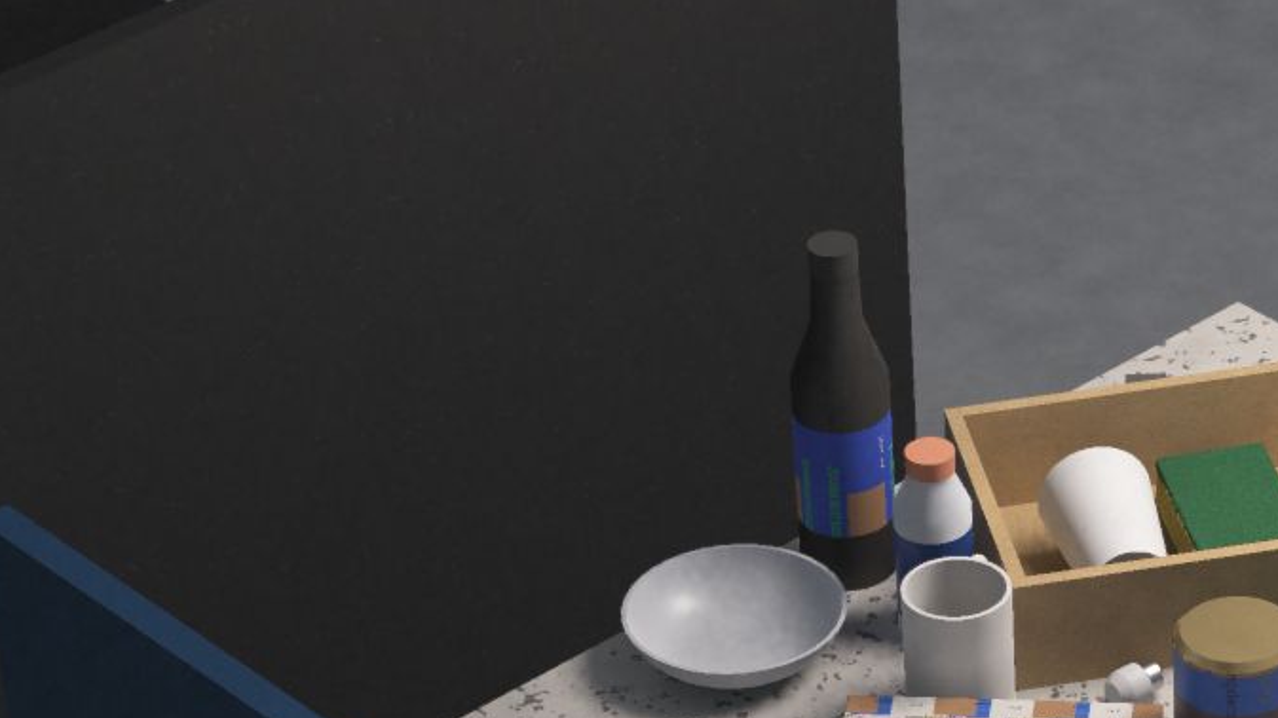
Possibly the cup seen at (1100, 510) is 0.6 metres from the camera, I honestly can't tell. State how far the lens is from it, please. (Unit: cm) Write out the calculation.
Actual size ~ 6.8 cm
Edge pixels: (1044, 521), (1151, 496)
Size in the image = sqrt((1151 - 1044)**2 + (521 - 496)**2) = 110 px
Focal length ~ 5790 px
Distance = focal length * actual size / size in the image = 5790 * 6.8 / 110 = 357.9 cm
